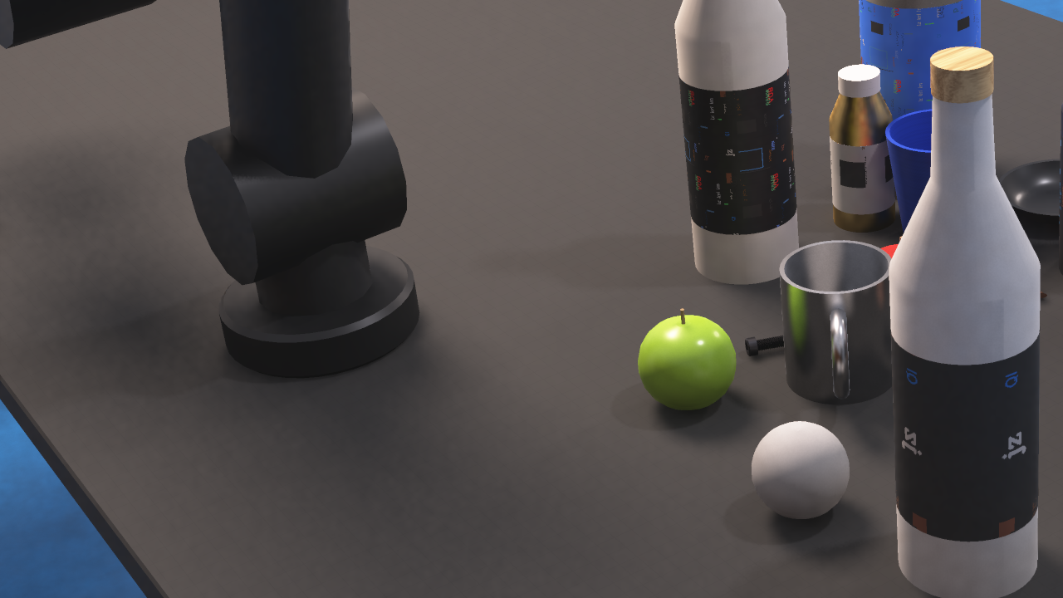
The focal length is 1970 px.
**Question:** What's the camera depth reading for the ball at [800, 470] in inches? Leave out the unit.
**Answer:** 43.9

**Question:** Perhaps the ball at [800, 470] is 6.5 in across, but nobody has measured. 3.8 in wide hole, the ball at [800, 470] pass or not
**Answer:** yes

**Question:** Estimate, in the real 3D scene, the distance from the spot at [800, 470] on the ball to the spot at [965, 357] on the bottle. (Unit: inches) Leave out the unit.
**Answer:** 6.1

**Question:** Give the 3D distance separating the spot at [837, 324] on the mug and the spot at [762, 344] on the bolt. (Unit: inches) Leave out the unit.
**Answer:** 4.6

